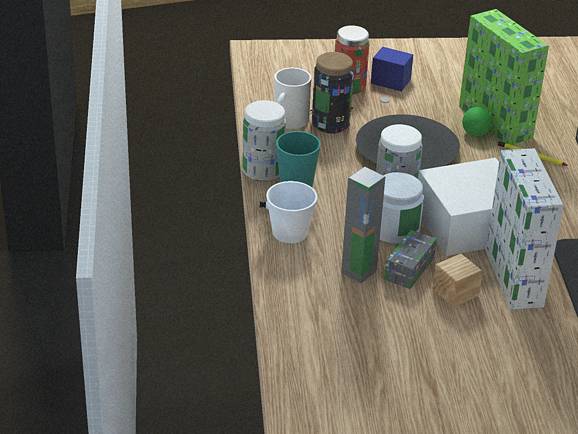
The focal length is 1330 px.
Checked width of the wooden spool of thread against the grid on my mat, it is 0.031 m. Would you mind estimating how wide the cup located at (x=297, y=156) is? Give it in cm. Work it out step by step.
Depth ≈ 232.0 cm
Edges: (277, 154), (316, 160)
Apparent span = √((316 - 277)² + (160 - 154)²) = 39 px
True span = depth · apparent span / focal length = 232.0 · 39 / 1330 = 6.8 cm
